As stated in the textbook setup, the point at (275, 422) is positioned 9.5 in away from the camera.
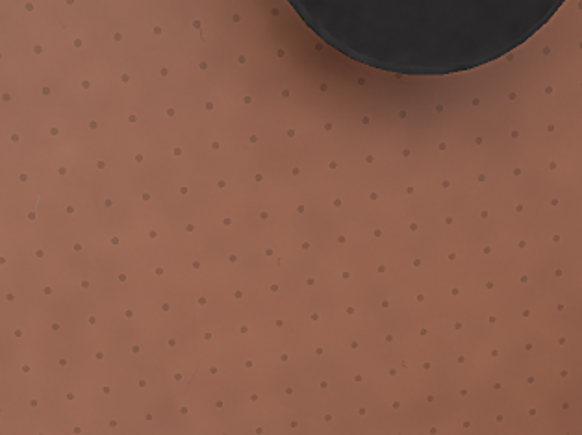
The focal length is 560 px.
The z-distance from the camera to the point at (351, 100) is 9.5 in.
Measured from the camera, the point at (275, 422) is 9.5 in away.
